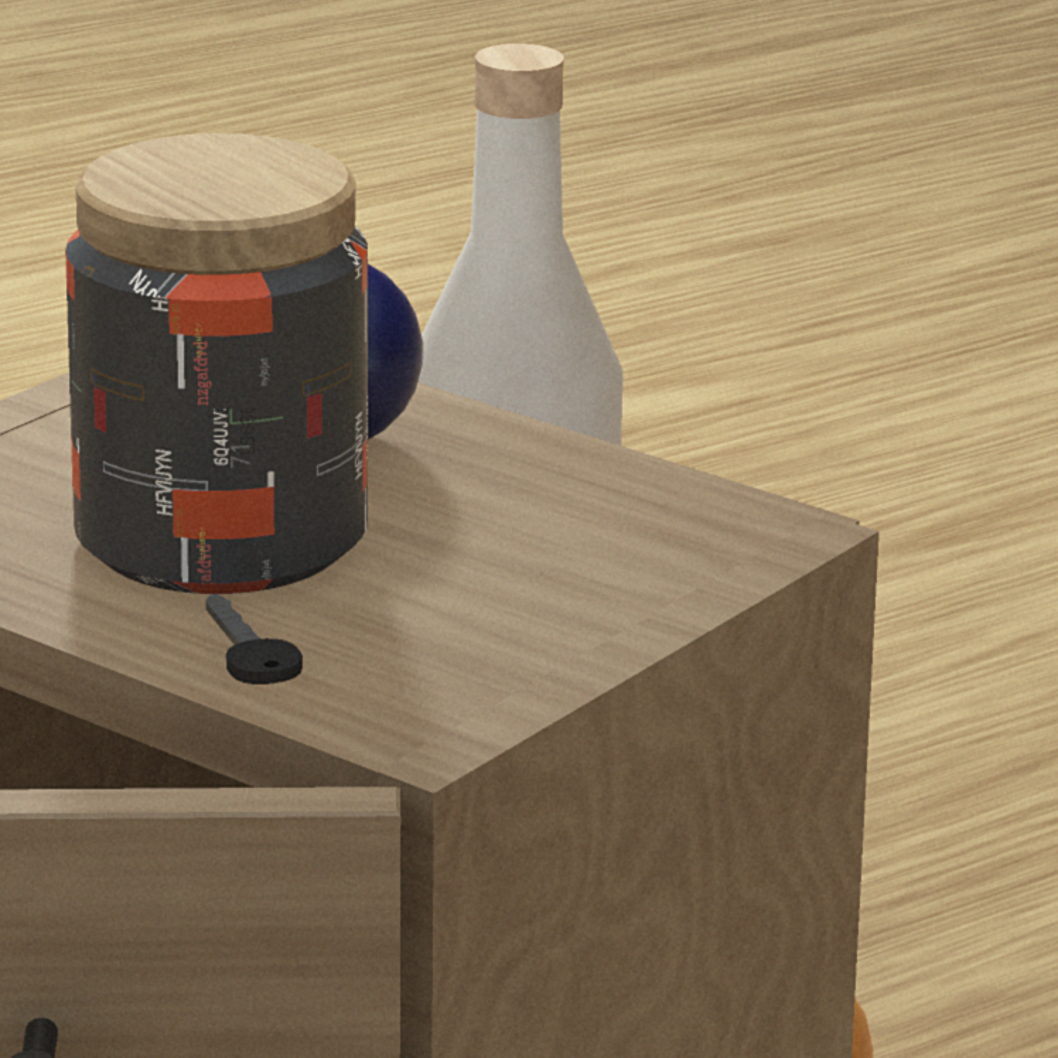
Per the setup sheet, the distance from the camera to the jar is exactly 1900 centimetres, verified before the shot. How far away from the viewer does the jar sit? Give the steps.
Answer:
1900 centimetres can't be right, so I'll go by the picture.
Real size: about 7.9 cm
Endpoints: (70, 363), (367, 363)
Apparent size = 367 - 70 = 297 px
Focal length: about 3980 px
Distance = focal length * real size / apparent size = 3980 * 7.9 / 297 = 105.9 cm
